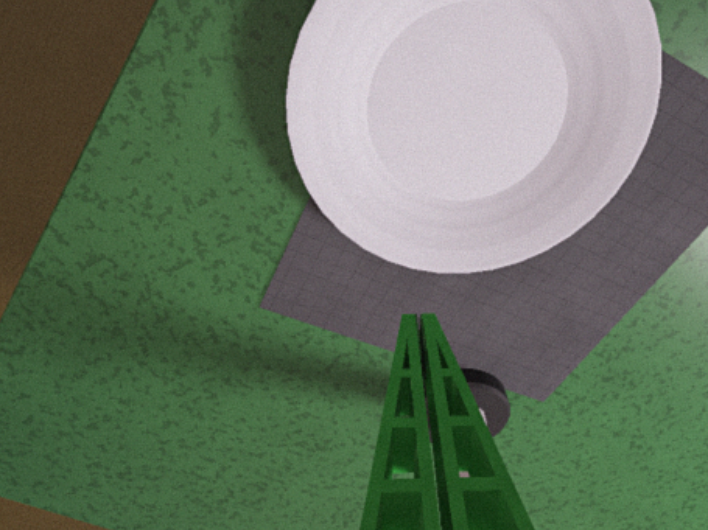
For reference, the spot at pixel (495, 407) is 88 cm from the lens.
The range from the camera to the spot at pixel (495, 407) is 88 cm.
